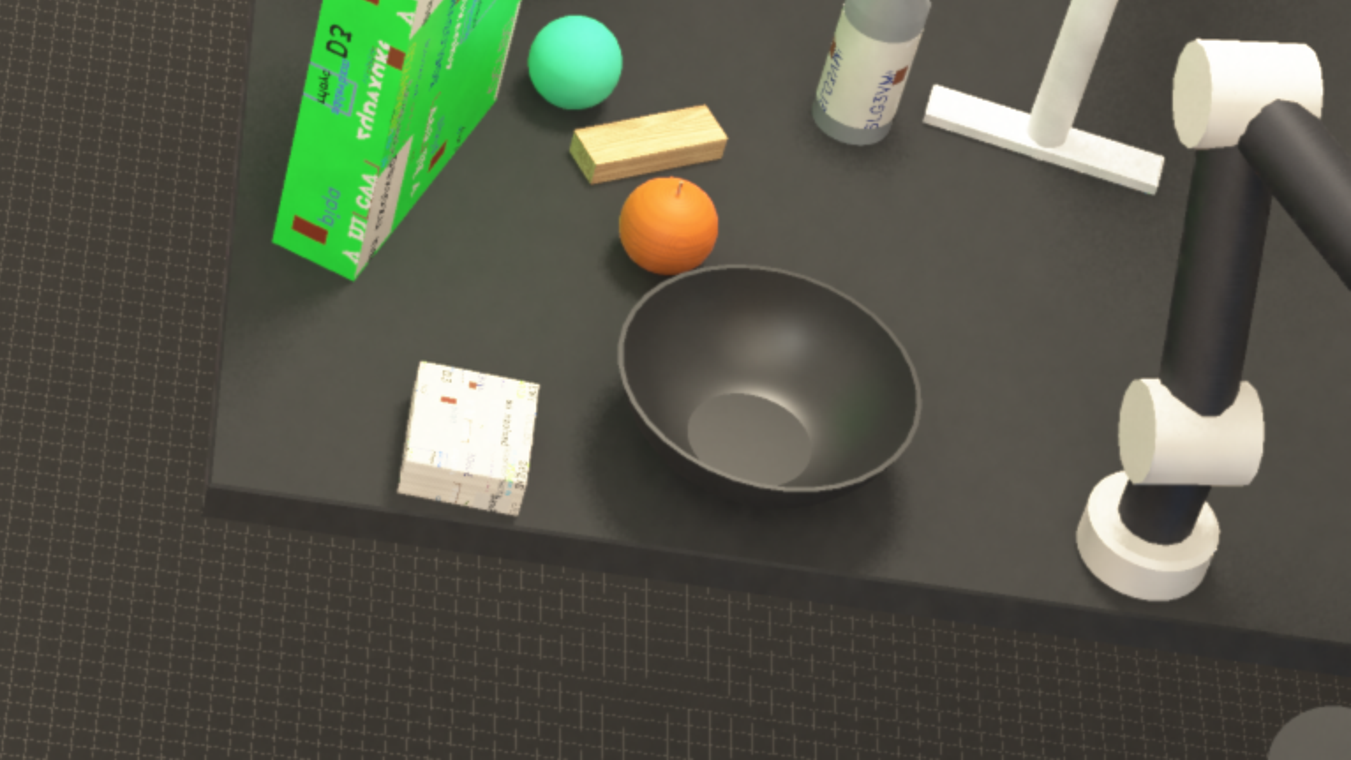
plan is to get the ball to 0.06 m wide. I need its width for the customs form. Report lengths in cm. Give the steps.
Distance from the camera ≈ 301.6 cm
Opposite edges: (542, 30), (607, 95)
Span in pixels = √((607 − 542)² + (95 − 30)²) = 92 px
Focal length ≈ 4700 px
True span = distance from the camera × span in pixels ÷ focal length = 301.6 × 92 ÷ 4700 = 5.9 cm
